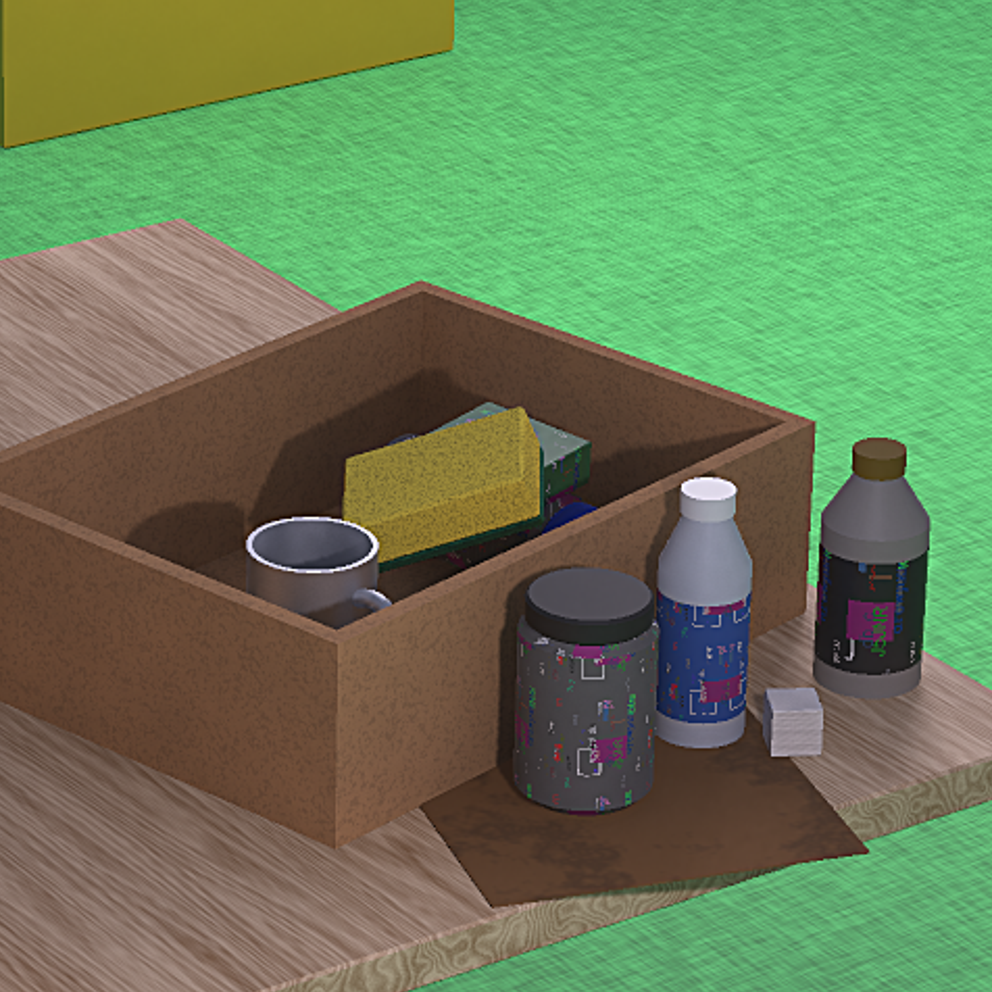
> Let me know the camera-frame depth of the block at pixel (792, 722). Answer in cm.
309
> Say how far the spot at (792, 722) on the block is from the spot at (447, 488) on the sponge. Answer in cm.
23
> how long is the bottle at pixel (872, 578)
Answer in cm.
15
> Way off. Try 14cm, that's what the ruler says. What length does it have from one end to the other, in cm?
14
